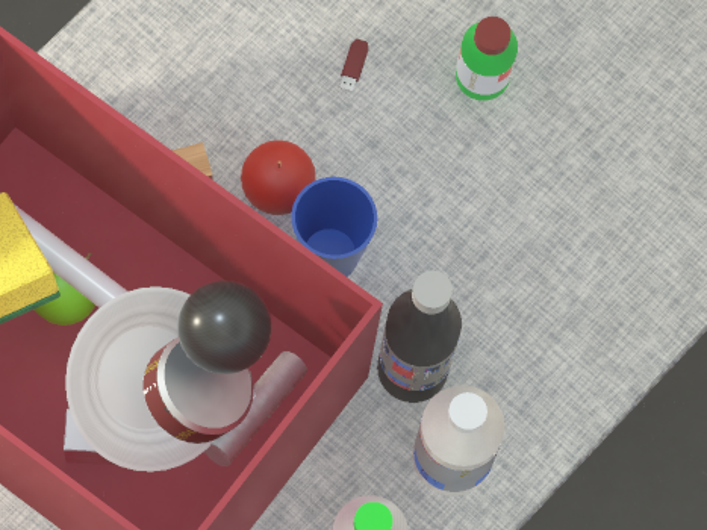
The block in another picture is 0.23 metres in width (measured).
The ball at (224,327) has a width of 0.07 metres.
